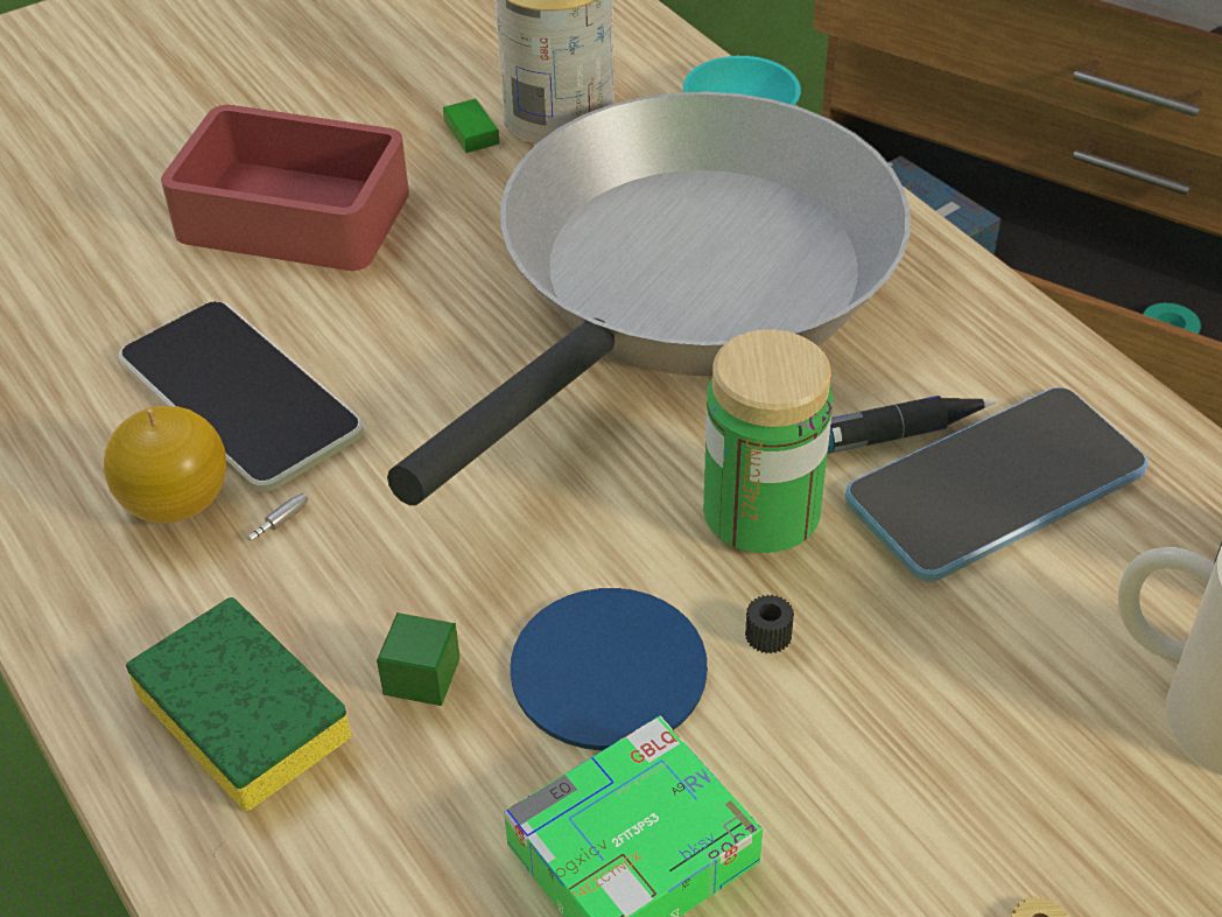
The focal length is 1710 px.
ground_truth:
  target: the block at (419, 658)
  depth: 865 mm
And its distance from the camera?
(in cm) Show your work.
Distance from the camera = 86.5 cm (your figure)
So the depth is 86.5 cm.
